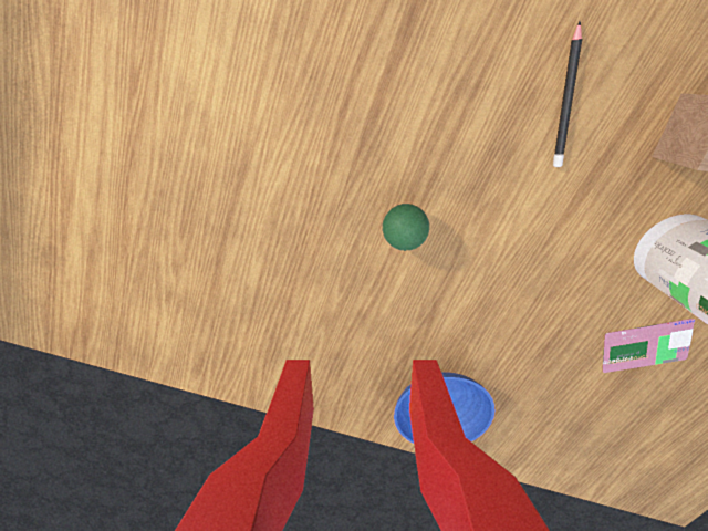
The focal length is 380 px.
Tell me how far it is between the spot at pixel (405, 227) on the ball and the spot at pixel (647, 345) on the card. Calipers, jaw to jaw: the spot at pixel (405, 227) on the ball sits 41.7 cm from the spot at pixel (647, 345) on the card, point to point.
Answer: 41.7 cm
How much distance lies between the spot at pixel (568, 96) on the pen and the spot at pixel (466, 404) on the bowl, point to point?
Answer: 43.9 cm
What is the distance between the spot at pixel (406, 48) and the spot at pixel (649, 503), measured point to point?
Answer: 88.9 cm
